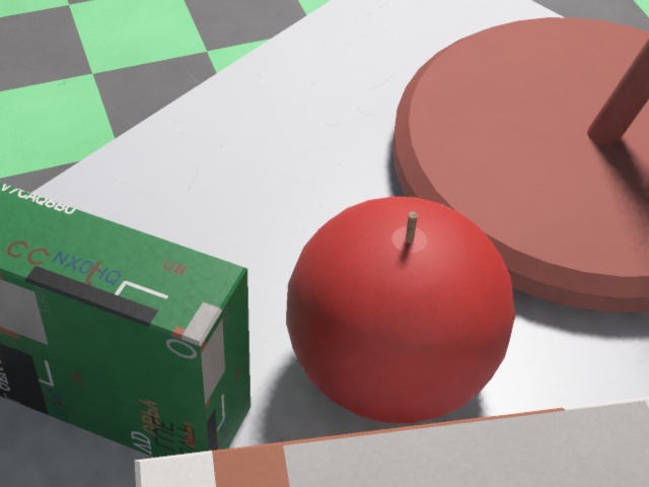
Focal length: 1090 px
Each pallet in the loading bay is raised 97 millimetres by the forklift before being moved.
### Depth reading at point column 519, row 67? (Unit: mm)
429 millimetres

